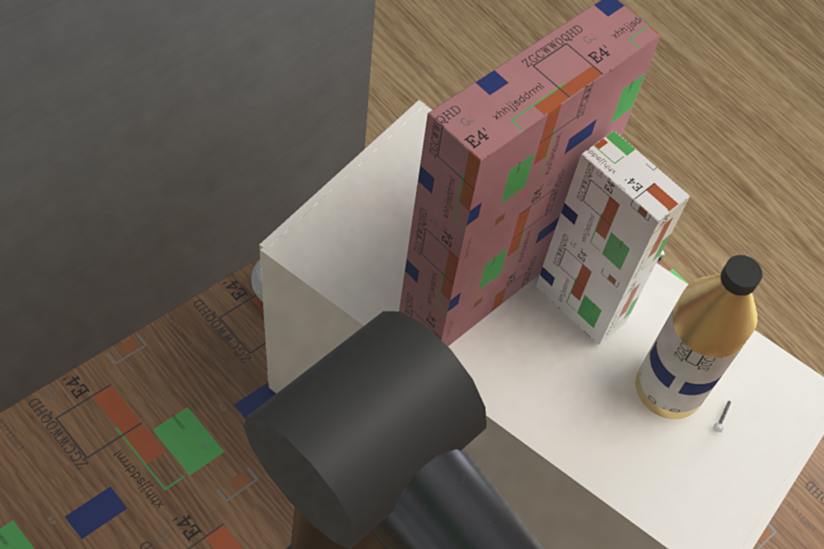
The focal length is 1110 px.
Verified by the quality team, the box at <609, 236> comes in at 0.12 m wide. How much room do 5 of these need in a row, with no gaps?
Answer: 0.6 m.
